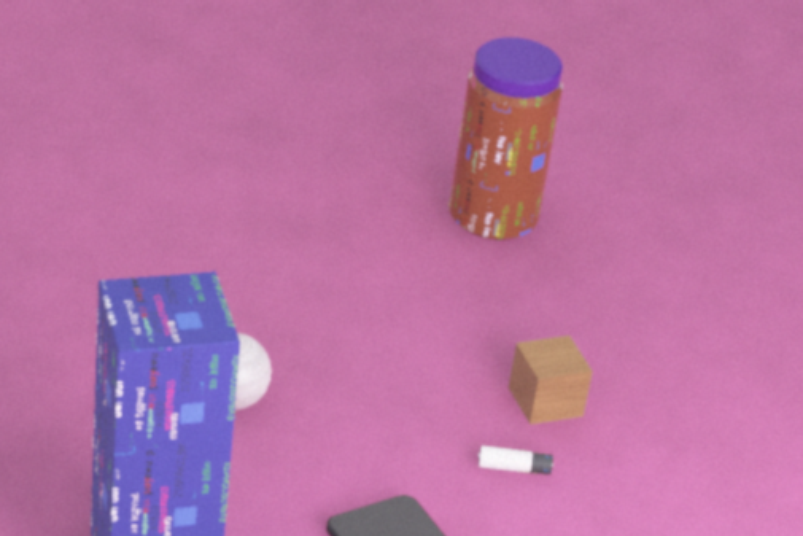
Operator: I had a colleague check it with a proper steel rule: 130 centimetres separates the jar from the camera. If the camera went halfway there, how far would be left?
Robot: It works out to 65 centimetres.
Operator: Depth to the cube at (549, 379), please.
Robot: 120 centimetres.
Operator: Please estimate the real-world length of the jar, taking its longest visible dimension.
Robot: It's 12 centimetres long.
